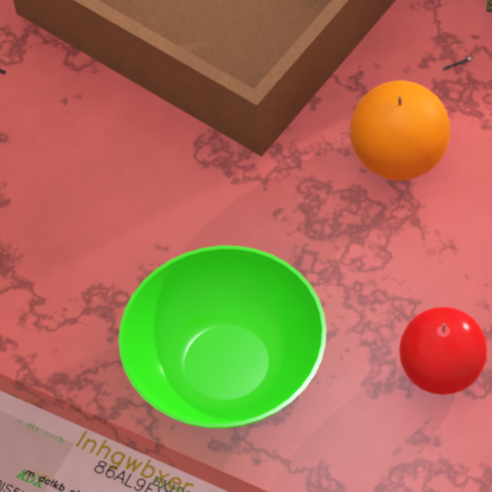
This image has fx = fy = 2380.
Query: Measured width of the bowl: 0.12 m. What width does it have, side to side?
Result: 0.12 m
